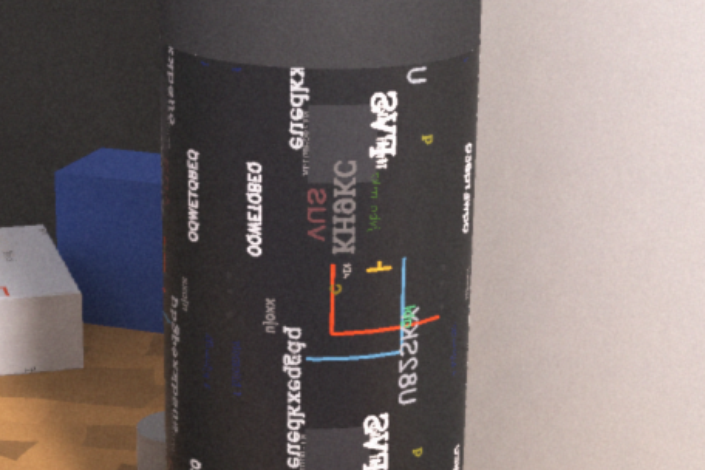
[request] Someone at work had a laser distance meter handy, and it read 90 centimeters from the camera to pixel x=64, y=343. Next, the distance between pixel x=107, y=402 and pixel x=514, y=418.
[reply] 24.4 centimeters
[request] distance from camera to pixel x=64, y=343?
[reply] 90 centimeters
